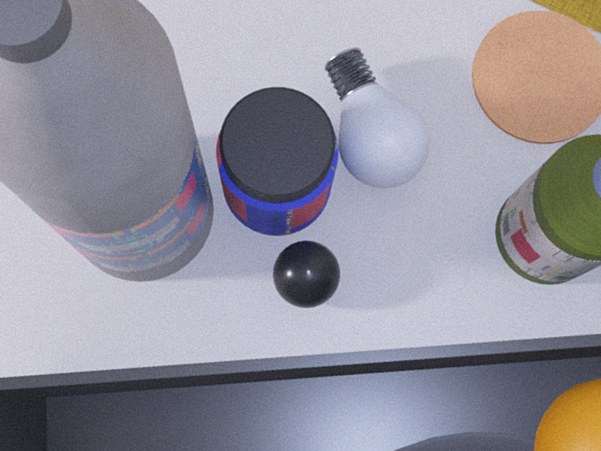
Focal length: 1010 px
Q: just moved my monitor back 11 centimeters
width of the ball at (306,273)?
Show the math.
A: Distance ≈ 58.2 cm
Edges: (273, 274), (339, 274)
Apparent span = 339 − 273 = 66 px
Real span = distance × apparent span / focal length = 58.2 × 66 / 1010 = 3.8 cm
